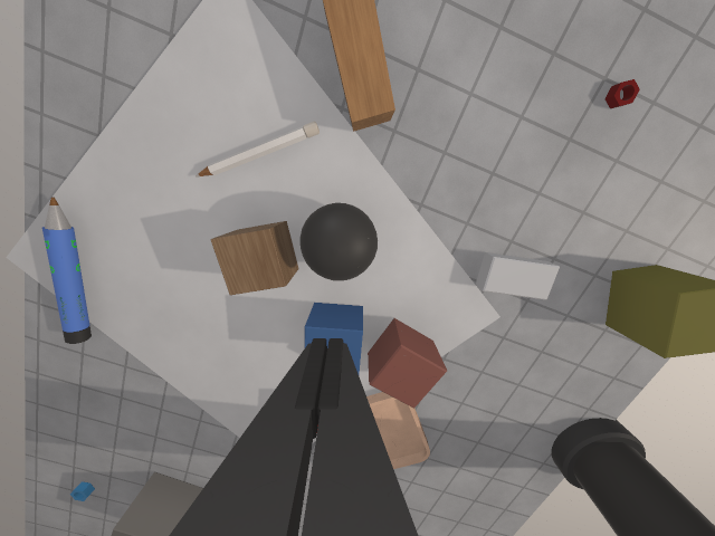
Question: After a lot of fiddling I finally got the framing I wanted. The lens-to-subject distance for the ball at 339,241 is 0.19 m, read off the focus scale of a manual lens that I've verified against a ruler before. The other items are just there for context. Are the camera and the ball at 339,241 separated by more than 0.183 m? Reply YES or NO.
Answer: YES

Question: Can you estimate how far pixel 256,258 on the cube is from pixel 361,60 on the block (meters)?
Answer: 0.163 m

